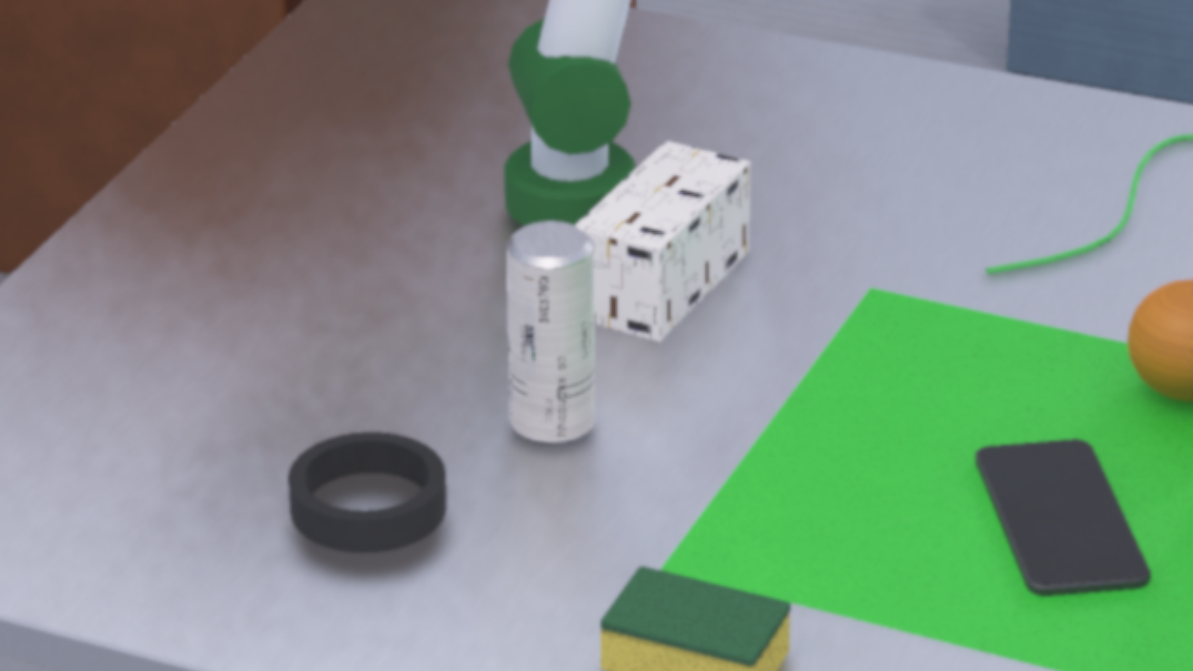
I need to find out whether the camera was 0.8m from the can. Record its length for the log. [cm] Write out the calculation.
Depth ≈ 225.2 cm
Edges: (550, 222), (550, 443)
Size in pixels = 443 − 222 = 221 px
Focal length ≈ 3660 px
Real size = depth × size in pixels / focal length = 225.2 × 221 / 3660 = 13.6 cm
